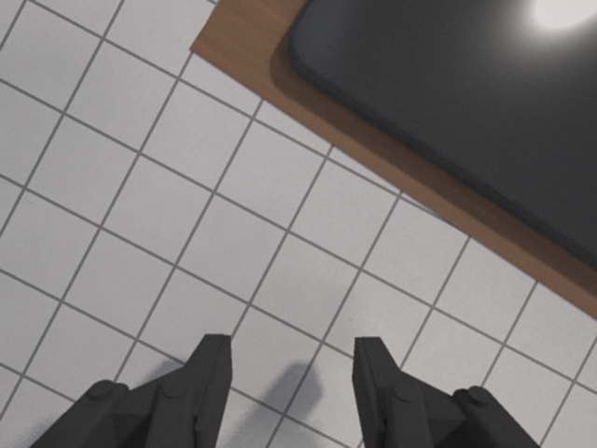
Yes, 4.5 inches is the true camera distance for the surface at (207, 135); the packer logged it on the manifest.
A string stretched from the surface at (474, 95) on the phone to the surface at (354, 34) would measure 1.6 inches.
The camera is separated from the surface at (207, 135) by 4.5 inches.
